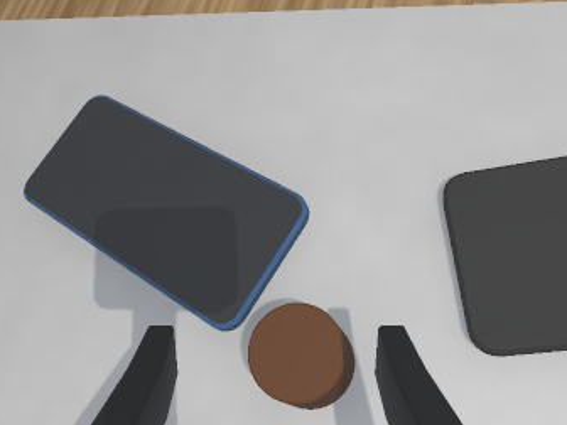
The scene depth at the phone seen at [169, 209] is 27.5 centimeters.
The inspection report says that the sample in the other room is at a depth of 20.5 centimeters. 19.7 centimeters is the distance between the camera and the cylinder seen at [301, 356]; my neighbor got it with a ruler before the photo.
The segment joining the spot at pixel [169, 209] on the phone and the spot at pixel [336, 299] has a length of 8.2 centimeters.
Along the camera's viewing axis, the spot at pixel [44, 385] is 24.4 centimeters out.
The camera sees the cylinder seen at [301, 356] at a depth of 19.7 centimeters.
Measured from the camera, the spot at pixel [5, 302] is 26.4 centimeters away.
